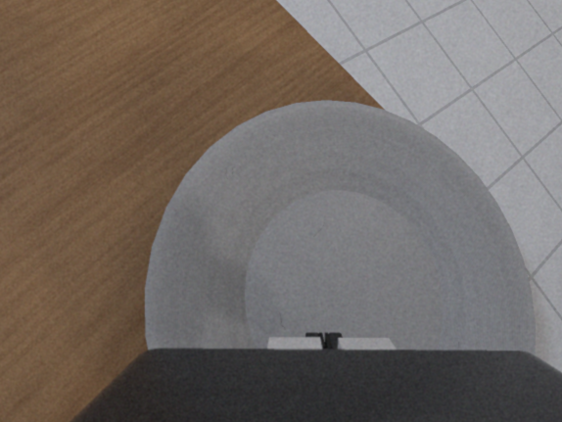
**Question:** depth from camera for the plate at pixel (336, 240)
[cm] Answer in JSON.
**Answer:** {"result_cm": 16.4}

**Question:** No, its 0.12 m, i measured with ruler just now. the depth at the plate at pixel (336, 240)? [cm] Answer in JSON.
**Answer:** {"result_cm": 12}

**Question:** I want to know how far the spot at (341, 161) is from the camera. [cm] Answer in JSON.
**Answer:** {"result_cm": 12.3}

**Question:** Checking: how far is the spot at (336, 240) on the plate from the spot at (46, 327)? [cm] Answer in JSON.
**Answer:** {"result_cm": 7.7}

